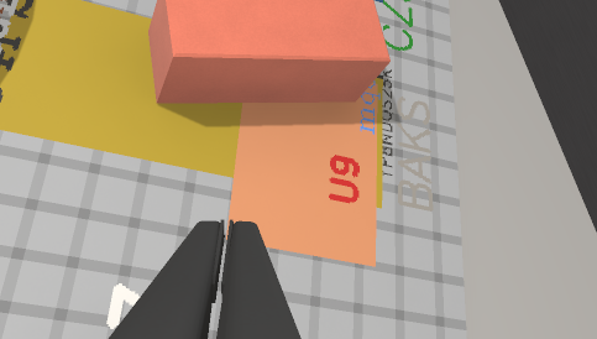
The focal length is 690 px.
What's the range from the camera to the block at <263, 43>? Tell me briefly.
It's about 24.1 centimeters away.
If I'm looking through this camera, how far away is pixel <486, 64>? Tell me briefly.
32.6 centimeters, roughly.
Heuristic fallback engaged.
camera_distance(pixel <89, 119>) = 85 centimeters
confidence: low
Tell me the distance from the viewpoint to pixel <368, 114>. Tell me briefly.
Estimated at 28.9 centimeters.
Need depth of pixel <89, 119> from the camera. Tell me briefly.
Approximately 24.5 centimeters.
